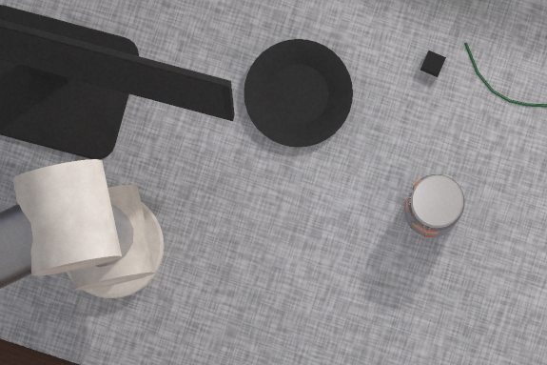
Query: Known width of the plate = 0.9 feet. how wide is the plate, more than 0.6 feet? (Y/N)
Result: Y
